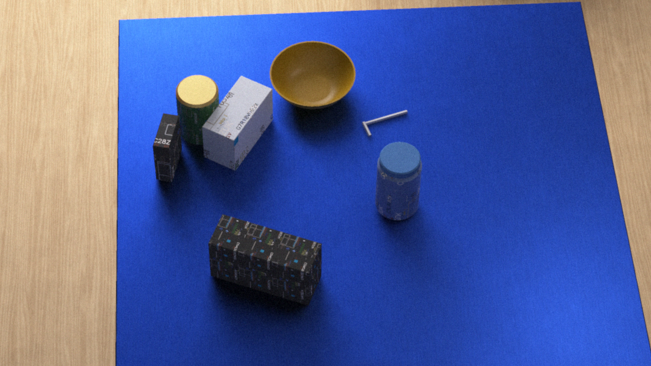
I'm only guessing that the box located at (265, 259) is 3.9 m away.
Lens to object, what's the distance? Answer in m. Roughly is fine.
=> 2.9
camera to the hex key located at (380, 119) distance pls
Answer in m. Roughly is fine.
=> 3.2
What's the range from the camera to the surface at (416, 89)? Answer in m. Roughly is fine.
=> 3.2
